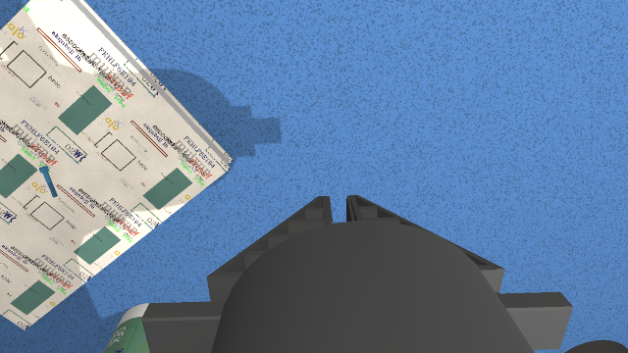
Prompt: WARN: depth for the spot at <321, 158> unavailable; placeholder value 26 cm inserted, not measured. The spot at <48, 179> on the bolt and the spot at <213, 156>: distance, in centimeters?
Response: 10.3 cm

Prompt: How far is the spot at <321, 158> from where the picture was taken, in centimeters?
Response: 27.5 cm

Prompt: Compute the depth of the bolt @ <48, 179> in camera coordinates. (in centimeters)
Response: 24.4 cm

